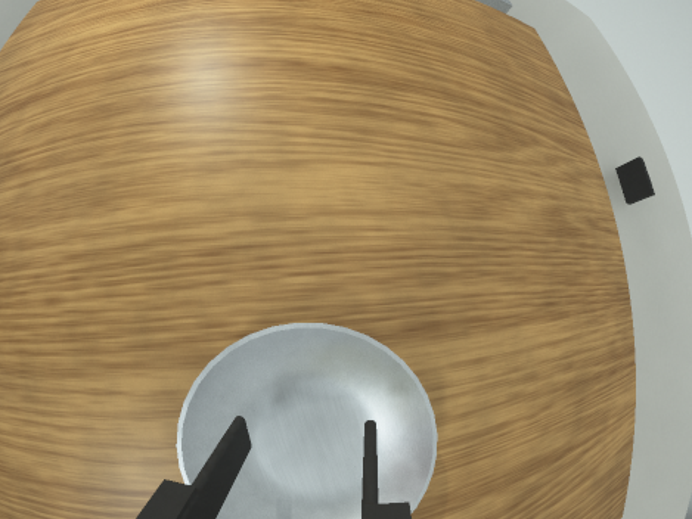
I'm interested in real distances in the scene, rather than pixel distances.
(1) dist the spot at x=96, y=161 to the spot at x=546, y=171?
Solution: 0.448 metres
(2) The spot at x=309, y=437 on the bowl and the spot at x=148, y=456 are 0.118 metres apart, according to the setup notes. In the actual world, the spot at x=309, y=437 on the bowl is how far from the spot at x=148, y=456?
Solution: 0.118 metres
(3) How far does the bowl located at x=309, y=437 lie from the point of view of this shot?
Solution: 0.187 metres
